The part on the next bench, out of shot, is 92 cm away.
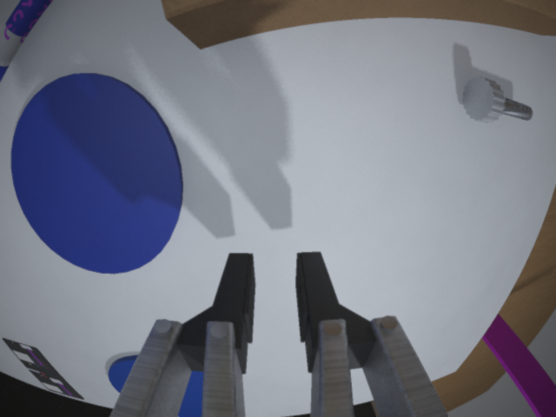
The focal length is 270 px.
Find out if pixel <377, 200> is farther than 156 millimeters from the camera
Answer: No
